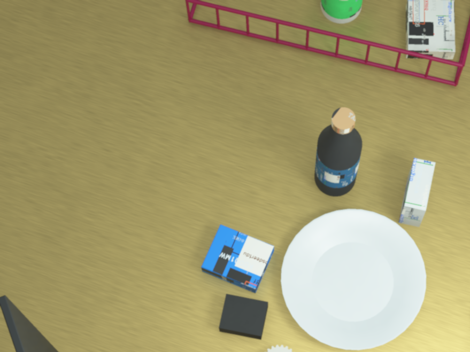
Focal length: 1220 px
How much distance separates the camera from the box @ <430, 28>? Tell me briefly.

Estimated at 1.79 meters.

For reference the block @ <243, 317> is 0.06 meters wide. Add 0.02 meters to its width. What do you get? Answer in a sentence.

Going by the figure you gave, it's 0.08 meters.

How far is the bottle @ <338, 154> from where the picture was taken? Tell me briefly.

1.59 meters.

